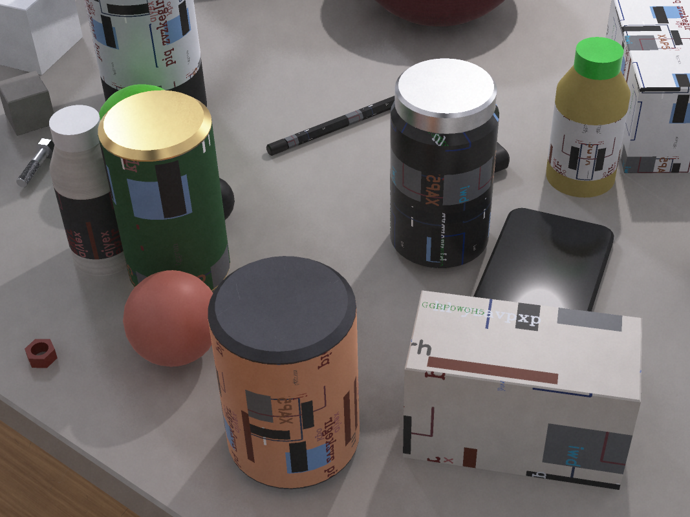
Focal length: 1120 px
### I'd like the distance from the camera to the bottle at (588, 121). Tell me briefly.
Around 0.732 m.

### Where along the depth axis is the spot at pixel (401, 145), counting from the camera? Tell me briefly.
Maybe 0.67 m.

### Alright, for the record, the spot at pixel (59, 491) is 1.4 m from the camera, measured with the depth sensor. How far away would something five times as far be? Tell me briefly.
That comes to 7 m.

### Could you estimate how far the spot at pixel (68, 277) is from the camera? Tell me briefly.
Depth: 0.737 m.

